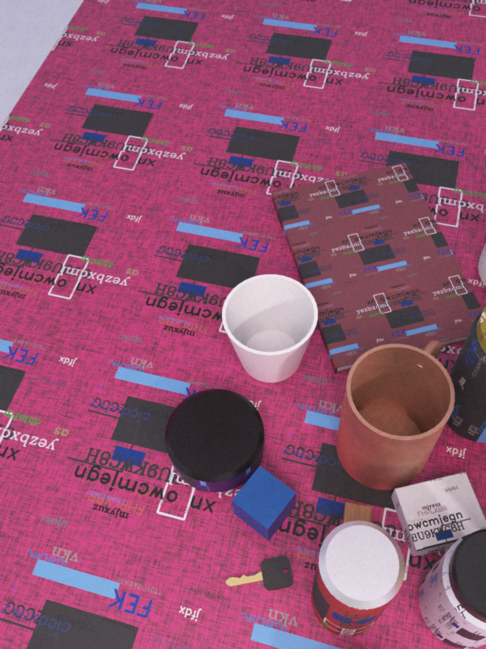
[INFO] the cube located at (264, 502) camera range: 0.536 m
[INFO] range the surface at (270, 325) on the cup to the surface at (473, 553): 0.291 m
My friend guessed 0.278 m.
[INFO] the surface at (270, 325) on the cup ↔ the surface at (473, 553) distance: 0.291 m
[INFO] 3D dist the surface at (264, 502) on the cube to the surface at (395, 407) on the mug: 0.154 m
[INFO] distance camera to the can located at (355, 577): 0.411 m
